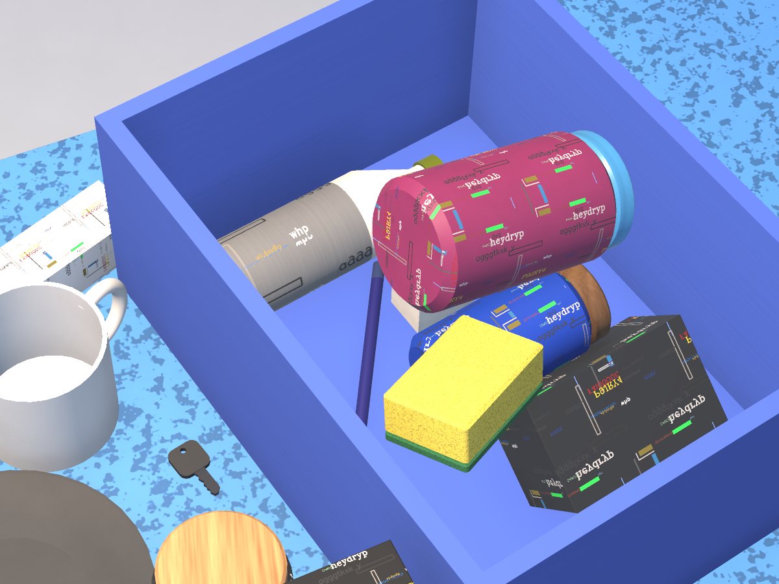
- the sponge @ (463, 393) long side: 0.09 m.
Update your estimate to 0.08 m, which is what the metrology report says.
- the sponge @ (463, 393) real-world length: 0.08 m.
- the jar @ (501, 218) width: 0.07 m.
